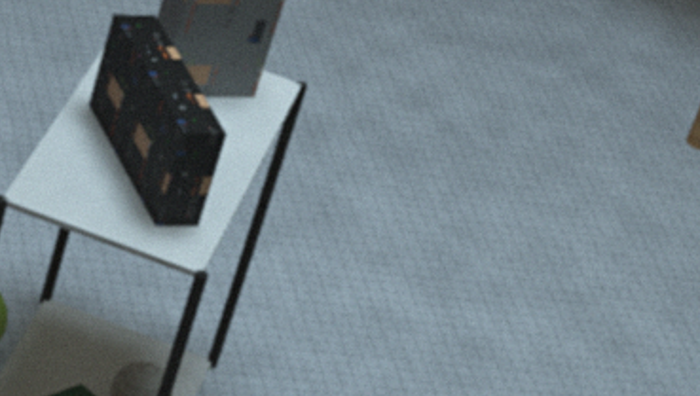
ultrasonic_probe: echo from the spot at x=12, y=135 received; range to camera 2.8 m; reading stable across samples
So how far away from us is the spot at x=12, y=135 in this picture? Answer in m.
Based on your figure, 2.8 m.
